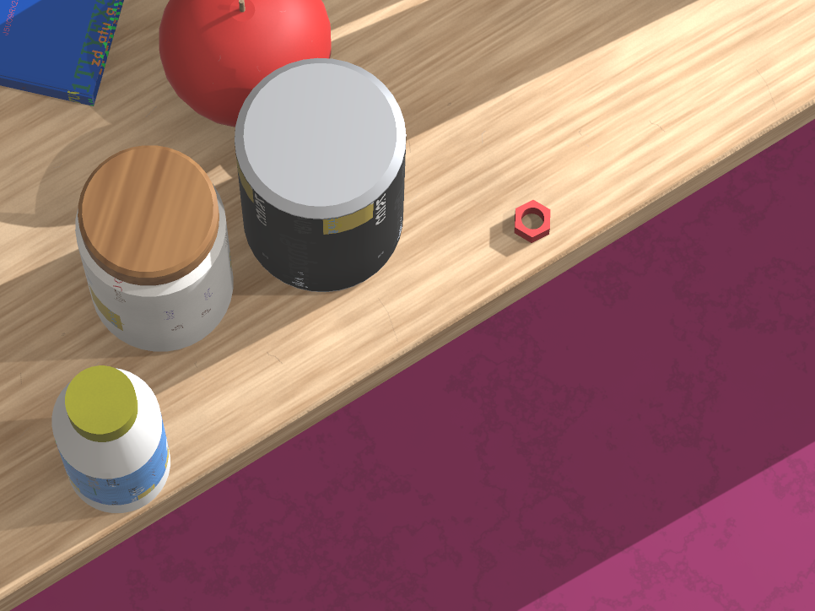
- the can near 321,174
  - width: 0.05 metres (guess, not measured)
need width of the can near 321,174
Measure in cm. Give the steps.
Distance ~ 135.1 cm
Endpoints: (238, 175), (404, 175)
Span in pixels = 404 - 238 = 166 px
Focal length ~ 3140 px
Real span = distance * span in pixels / focal length = 135.1 * 166 / 3140 = 7.1 cm
